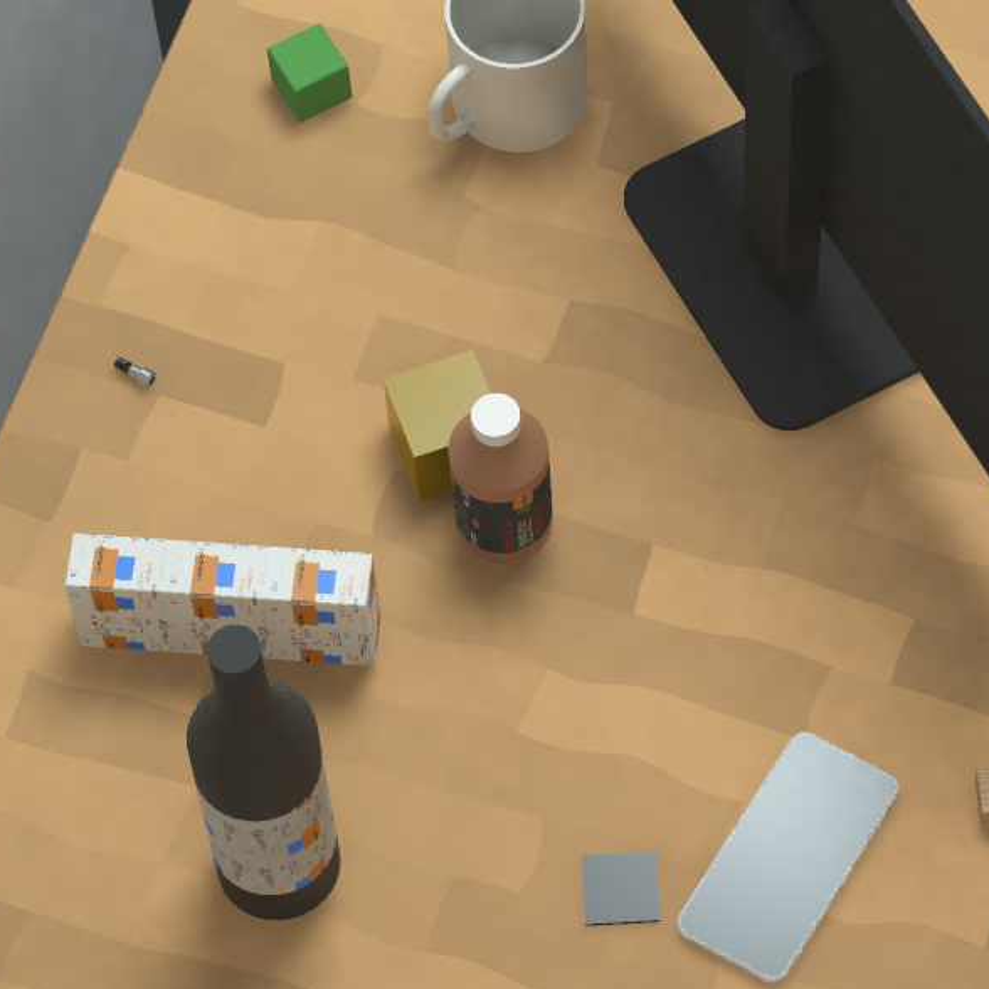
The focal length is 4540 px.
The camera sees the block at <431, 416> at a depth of 2.9 meters.
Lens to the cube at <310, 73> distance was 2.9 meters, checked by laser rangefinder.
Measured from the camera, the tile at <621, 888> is 2.7 meters away.
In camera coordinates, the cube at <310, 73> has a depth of 2.9 meters.
